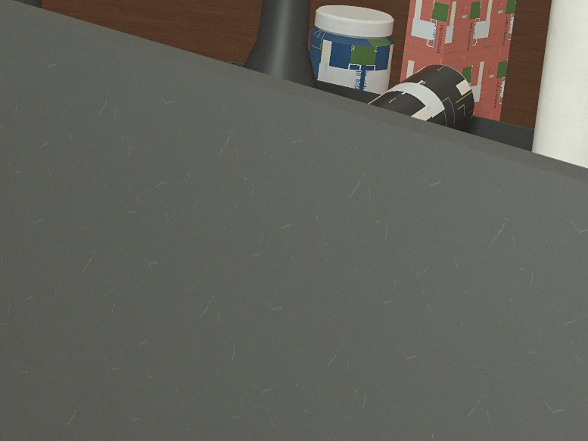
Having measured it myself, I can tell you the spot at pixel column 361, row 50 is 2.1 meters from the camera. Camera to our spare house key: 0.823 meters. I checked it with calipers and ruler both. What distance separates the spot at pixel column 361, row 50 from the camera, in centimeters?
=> 210
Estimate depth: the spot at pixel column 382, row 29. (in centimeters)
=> 210.7
